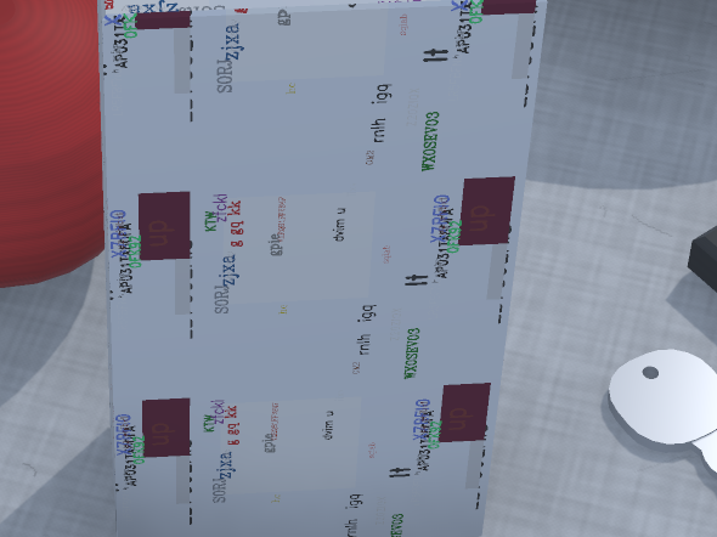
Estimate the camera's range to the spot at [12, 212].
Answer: Estimated at 690 mm.
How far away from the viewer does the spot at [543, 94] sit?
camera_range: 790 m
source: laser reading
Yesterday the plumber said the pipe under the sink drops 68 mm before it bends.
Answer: It looks closer to 791 mm, so I'd double-check that 790 m.
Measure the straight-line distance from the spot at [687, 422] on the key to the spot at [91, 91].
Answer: I'd say 163 mm.
